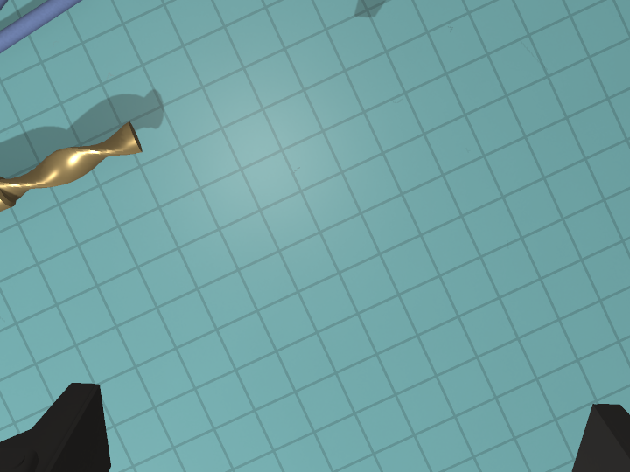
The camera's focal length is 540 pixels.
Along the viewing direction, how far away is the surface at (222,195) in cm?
roughly 19.6 cm

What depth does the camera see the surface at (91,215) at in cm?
roughly 19.6 cm

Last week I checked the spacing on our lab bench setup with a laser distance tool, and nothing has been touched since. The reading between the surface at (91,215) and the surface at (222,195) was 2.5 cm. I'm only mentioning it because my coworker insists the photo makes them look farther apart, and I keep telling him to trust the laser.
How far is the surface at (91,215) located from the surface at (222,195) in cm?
2.5 cm

